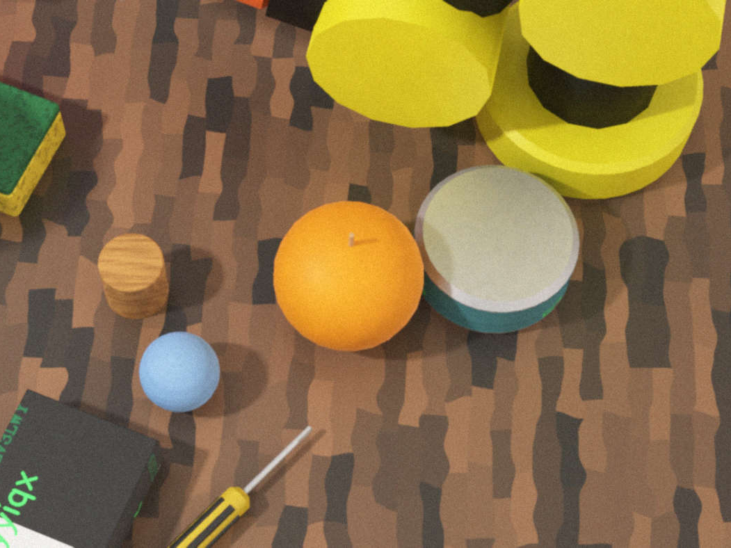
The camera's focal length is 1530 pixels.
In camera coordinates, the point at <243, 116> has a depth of 847 mm.
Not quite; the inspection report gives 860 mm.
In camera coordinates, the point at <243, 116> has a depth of 860 mm.
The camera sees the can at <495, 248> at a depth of 790 mm.
